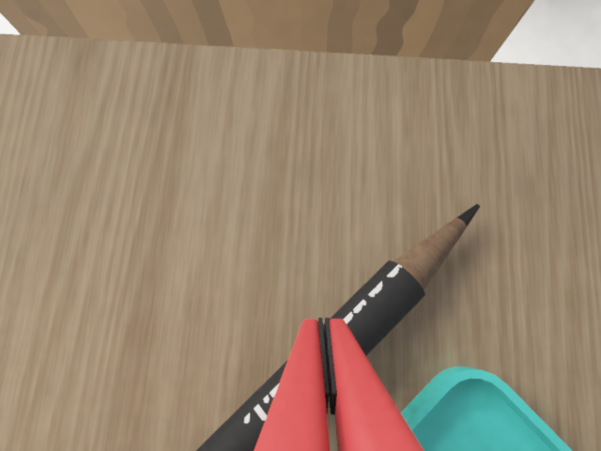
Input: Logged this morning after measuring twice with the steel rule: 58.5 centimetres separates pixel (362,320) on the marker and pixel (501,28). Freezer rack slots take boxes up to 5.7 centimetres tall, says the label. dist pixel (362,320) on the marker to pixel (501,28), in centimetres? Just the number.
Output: 58.5
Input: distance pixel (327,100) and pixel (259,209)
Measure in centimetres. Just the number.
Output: 7.2
